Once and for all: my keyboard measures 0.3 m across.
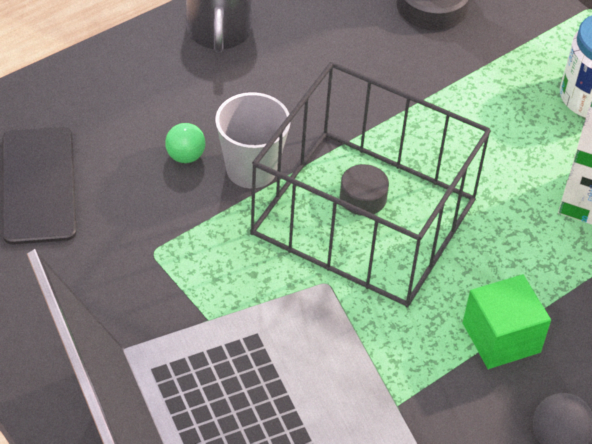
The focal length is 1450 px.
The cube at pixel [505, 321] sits 1.4 m from the camera.
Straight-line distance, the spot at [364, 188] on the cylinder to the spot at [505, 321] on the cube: 0.2 m.
